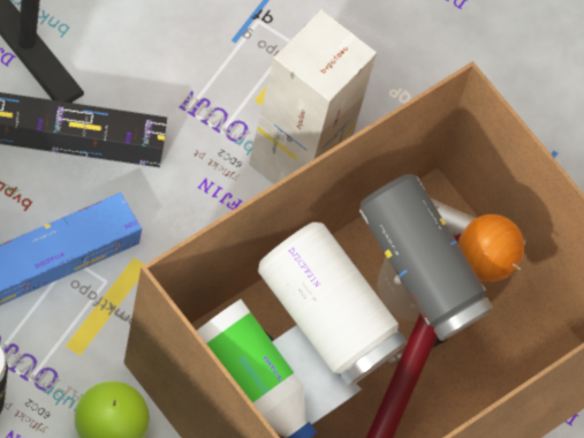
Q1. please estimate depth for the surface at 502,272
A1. 3.23 m.

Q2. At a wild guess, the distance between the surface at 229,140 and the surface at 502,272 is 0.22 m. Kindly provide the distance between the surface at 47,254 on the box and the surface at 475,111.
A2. 0.45 m.

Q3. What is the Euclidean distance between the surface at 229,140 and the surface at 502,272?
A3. 0.37 m.

